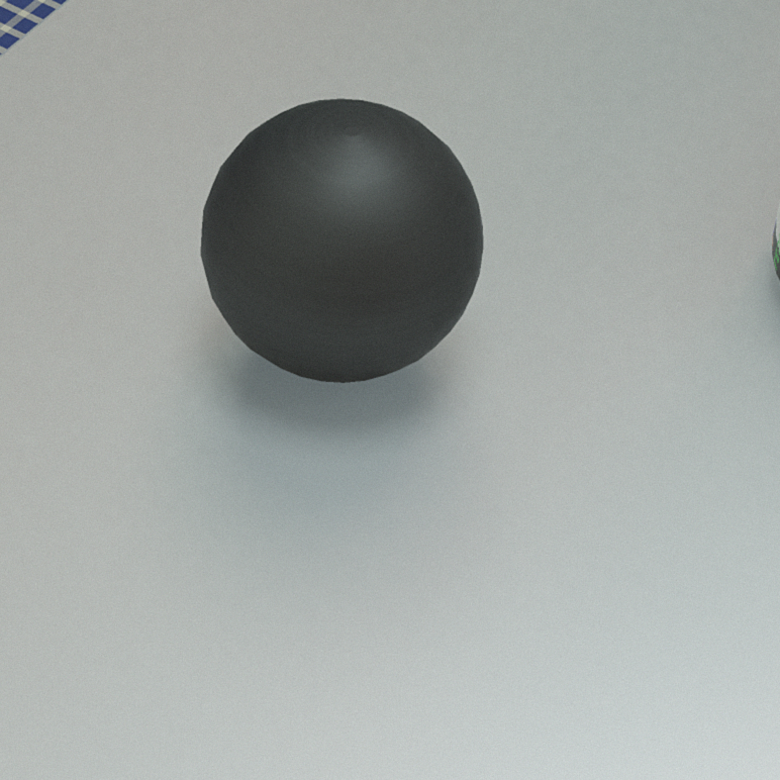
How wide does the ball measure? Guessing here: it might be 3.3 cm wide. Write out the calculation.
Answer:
Distance ≈ 53.3 cm
Edges: (235, 149), (448, 332)
Size in the image = sqrt((448 - 235)^2 + (332 - 149)^2) = 281 px
Focal length ≈ 3220 px
True size = distance * size in the image / focal length = 53.3 * 281 / 3220 = 4.7 cm
